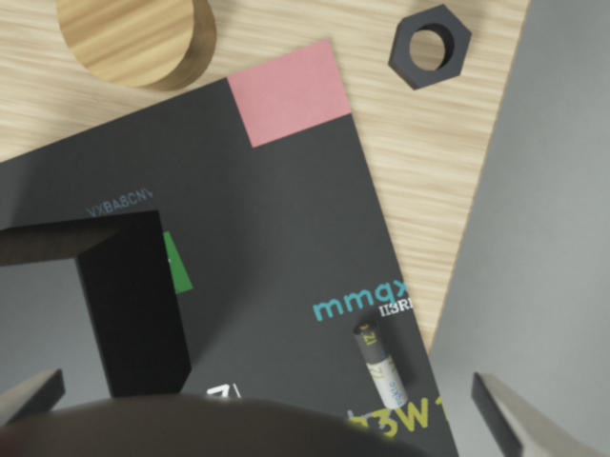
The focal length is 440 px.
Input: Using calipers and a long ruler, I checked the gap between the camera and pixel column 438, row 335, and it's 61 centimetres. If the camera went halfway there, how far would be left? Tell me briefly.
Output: It works out to 30.5 centimetres.
